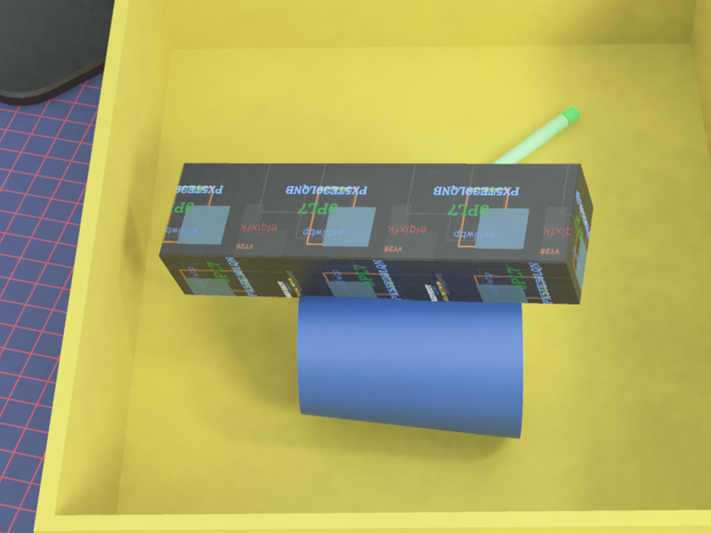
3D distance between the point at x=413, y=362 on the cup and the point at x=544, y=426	0.087 metres
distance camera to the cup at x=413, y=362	0.788 metres
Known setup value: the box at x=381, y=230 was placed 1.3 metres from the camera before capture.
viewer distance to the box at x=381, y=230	1.3 metres
